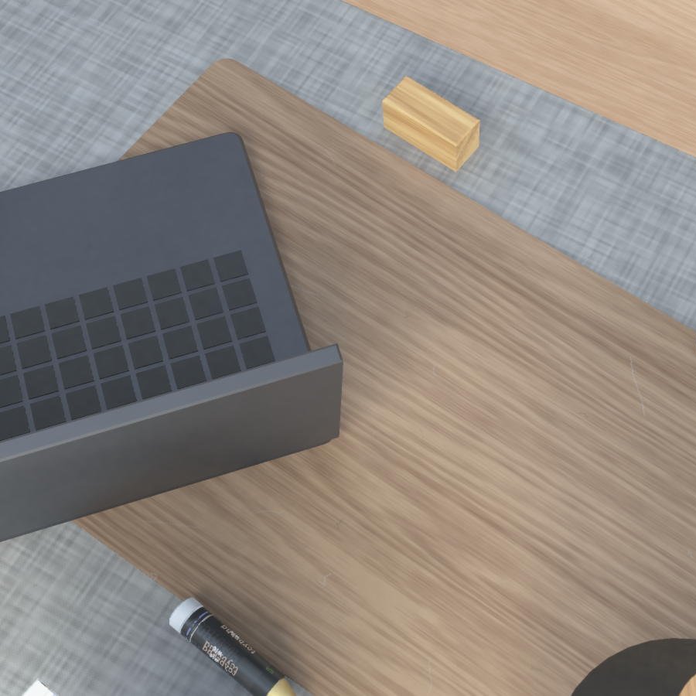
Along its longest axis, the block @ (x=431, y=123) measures 6.1 cm.
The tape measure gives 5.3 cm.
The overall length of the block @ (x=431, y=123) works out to 5.3 cm.
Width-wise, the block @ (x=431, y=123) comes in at 2.9 cm.
